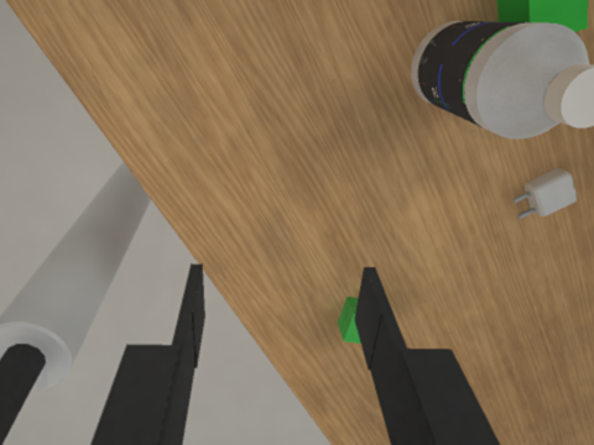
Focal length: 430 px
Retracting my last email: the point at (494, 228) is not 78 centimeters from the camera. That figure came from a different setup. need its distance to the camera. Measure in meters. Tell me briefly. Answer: The point at (494, 228) sits about 0.442 m away.
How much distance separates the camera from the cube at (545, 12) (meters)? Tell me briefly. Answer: 0.318 m, roughly.
